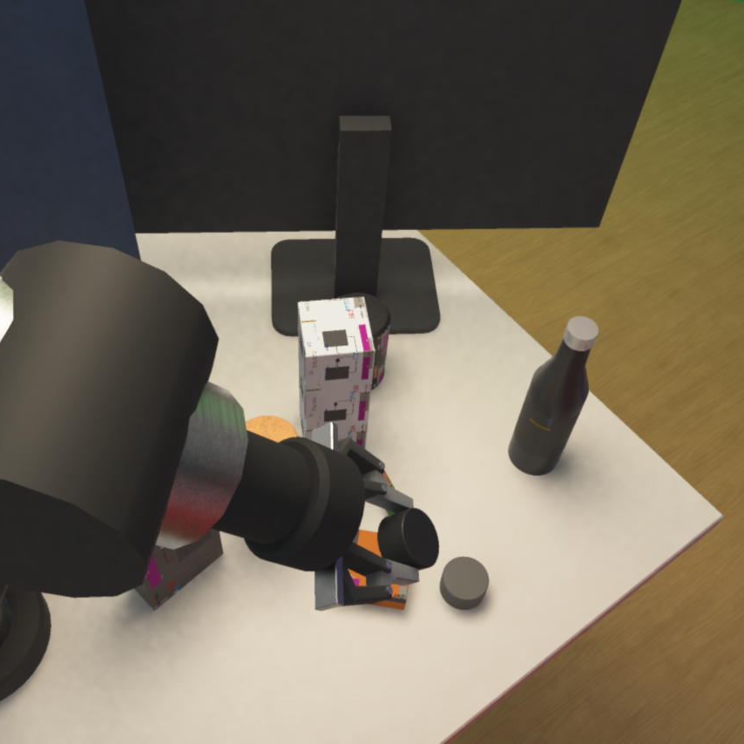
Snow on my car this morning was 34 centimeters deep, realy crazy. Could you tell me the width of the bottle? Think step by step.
Distance from the camera ≈ 89.6 cm
Opposite edges: (530, 384), (582, 406)
Apparent size = √((582 − 530)² + (406 − 384)²) = 56 px
Focal length ≈ 860 px
Actual size = distance from the camera × apparent size / focal length = 89.6 × 56 / 860 = 5.8 cm
